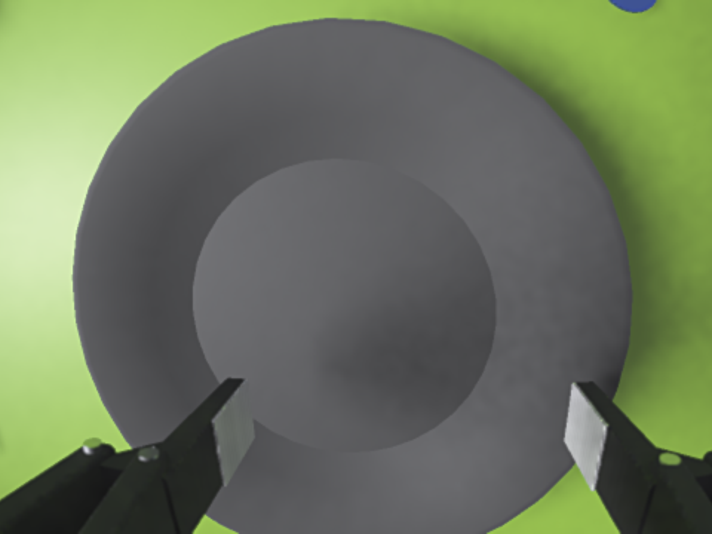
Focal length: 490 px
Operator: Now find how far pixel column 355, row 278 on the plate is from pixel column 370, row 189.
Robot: The vector from pixel column 355, row 278 on the plate to pixel column 370, row 189 has a length of 1.2 inches.
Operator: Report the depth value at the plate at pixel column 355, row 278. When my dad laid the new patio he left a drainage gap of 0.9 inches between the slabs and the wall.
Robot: The range from the camera to the plate at pixel column 355, row 278 is 6.3 inches.
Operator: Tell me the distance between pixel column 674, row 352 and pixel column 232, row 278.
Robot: Going straight from pixel column 674, row 352 to pixel column 232, row 278 covers 6.5 inches.
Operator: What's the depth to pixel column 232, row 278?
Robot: In camera coordinates, pixel column 232, row 278 has a depth of 6.6 inches.
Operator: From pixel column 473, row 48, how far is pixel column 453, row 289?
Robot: Taking depth into account, pixel column 473, row 48 and pixel column 453, row 289 are 3.1 inches apart.
